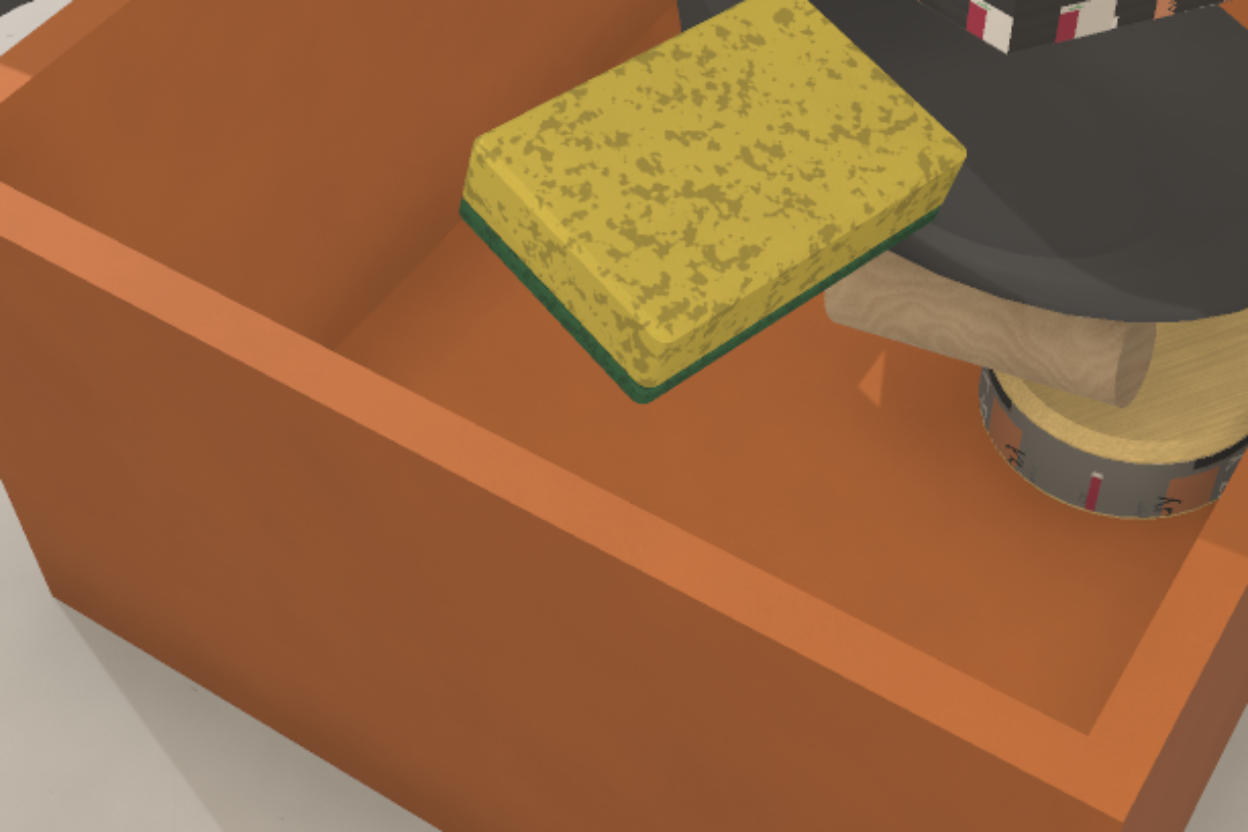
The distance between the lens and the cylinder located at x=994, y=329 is 21.7 in.
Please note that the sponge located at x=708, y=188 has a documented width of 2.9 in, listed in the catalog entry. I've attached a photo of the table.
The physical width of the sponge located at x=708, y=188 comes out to 2.9 in.
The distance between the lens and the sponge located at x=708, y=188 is 18.6 in.
